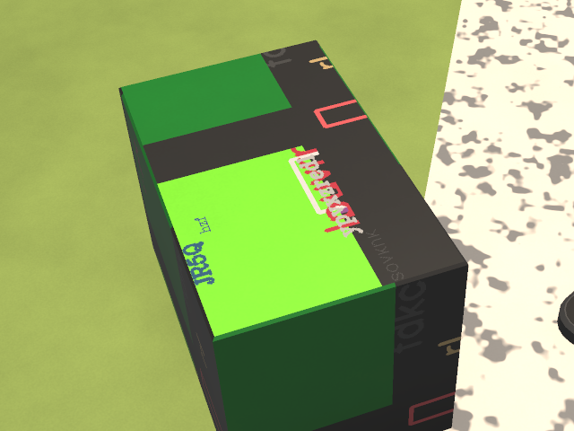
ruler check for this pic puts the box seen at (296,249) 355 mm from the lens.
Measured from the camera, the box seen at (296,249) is 355 mm away.
